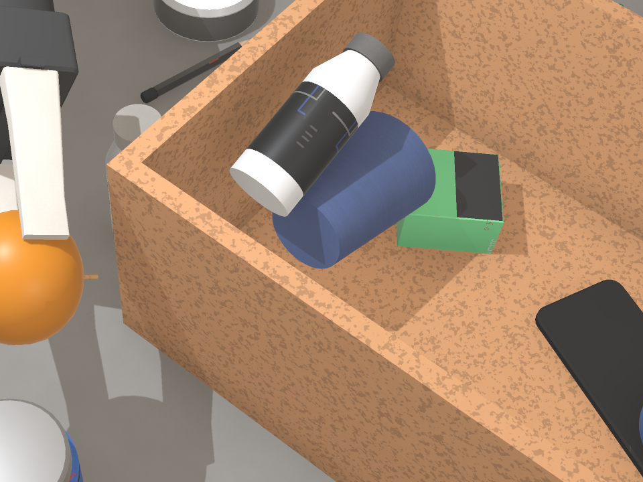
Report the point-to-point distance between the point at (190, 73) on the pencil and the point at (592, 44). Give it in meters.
0.304 metres
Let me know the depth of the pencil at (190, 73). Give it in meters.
0.84 metres
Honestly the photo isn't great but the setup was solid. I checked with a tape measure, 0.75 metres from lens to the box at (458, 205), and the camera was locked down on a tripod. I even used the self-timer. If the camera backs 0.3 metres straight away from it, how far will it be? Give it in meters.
1.05 metres
